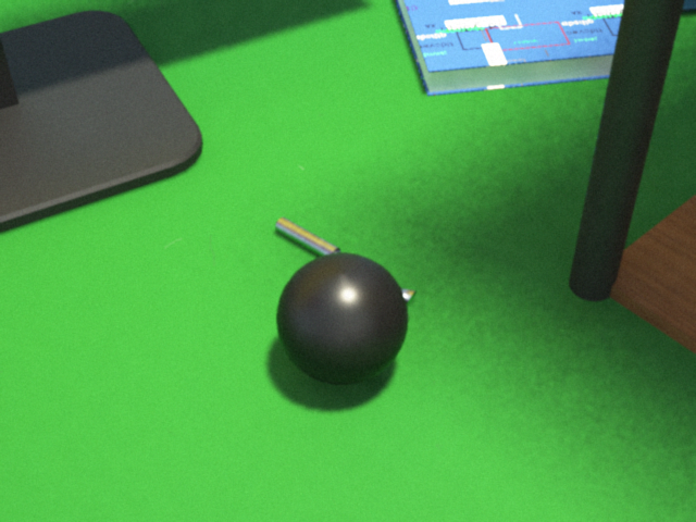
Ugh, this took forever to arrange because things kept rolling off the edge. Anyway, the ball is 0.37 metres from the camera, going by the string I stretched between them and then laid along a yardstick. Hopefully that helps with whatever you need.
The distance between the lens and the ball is 0.37 metres.
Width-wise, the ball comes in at 0.047 metres.
